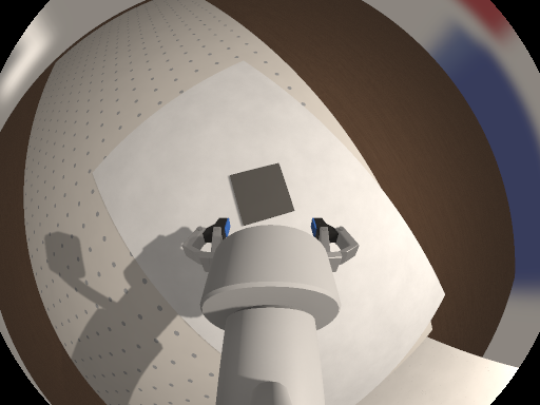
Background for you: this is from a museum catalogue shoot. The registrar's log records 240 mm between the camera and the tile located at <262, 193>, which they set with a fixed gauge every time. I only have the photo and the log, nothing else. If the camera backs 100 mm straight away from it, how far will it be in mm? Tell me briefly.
That would be 340 mm.

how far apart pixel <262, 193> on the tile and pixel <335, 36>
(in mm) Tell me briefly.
It comes to 2200 mm.

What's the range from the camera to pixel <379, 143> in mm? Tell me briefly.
Depth: 1077 mm.

